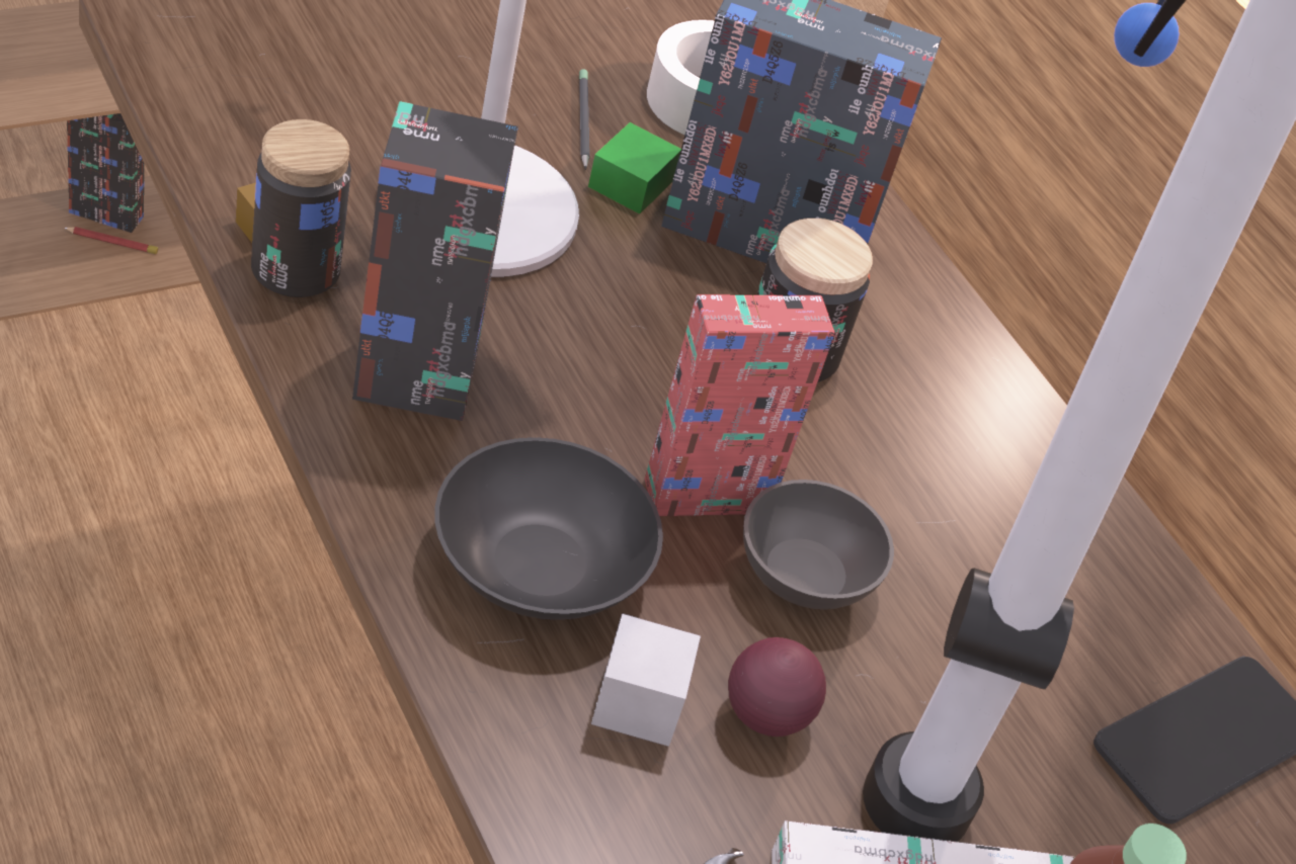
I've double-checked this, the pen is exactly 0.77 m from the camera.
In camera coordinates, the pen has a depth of 0.77 m.
